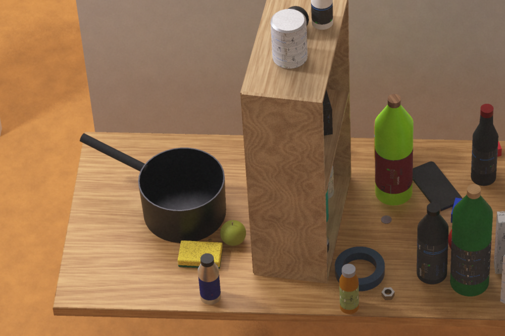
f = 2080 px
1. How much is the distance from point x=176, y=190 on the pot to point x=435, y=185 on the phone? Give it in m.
0.61
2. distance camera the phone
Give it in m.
4.9
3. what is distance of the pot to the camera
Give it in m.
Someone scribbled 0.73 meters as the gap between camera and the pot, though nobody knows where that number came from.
4.91
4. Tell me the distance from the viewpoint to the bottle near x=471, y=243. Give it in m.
4.54
